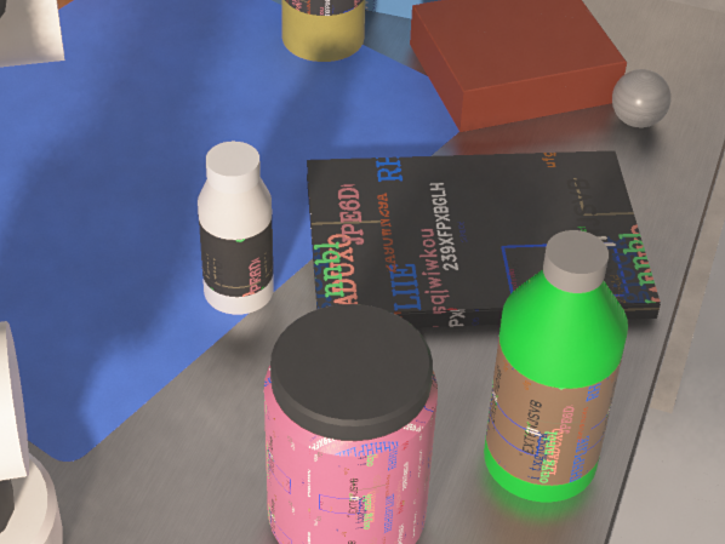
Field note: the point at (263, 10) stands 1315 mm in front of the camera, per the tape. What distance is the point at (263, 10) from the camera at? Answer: 1315 mm
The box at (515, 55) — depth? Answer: approx. 1209 mm
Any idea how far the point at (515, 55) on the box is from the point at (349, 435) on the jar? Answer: approx. 496 mm
